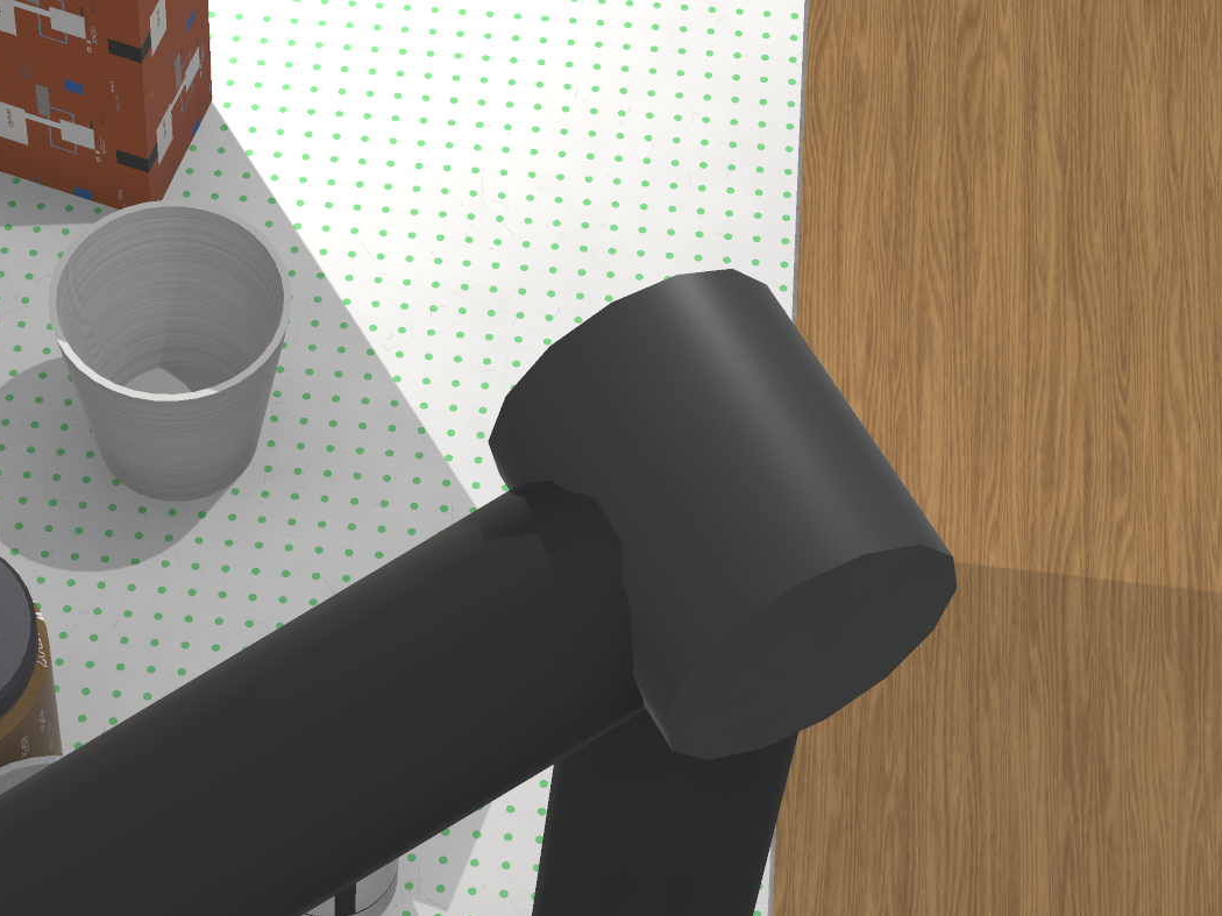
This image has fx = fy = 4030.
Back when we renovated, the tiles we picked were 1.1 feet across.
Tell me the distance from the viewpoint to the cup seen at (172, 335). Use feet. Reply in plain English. The camera is separated from the cup seen at (172, 335) by 5.2 feet.
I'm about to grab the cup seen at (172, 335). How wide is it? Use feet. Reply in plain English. The span of the cup seen at (172, 335) from edge to edge is 0.3 feet.
